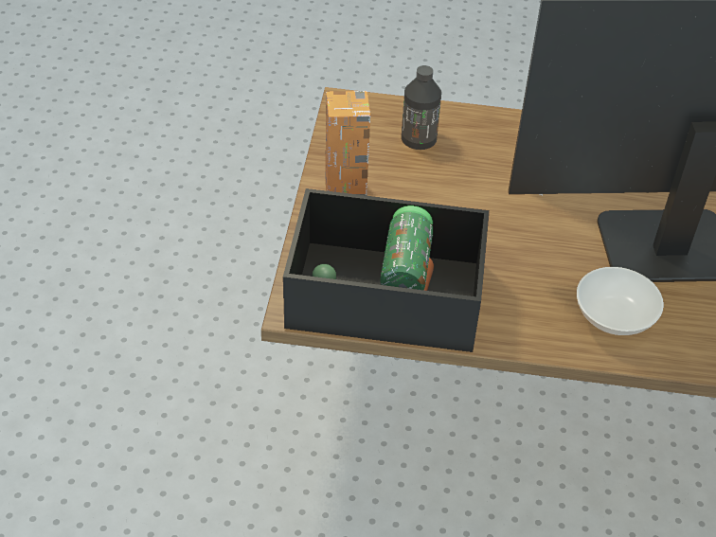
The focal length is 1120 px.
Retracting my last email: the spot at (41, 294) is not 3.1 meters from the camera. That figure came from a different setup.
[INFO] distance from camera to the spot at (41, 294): 2.7 meters.
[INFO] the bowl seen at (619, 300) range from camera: 1.83 meters.
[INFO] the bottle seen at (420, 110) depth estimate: 2.02 meters.
